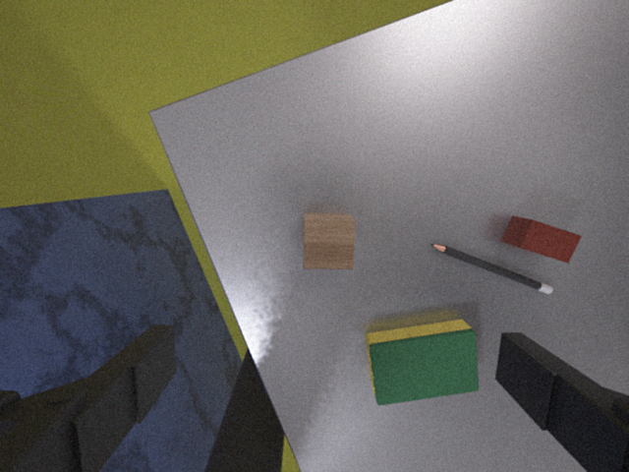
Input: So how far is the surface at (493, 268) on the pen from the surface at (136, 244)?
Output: approx. 0.787 meters
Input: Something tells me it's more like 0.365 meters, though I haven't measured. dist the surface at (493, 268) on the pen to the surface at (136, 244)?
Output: approx. 0.787 meters
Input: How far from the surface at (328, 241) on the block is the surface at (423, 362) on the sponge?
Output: approx. 0.149 meters
